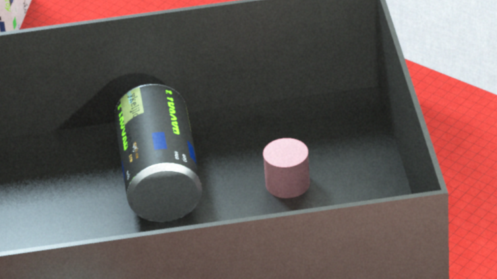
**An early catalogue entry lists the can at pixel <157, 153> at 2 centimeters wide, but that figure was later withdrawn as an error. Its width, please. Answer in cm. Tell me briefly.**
The true width of the can at pixel <157, 153> is 7 centimeters.

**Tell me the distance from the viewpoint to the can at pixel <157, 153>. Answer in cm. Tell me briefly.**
The depth of the can at pixel <157, 153> is 200 centimeters.

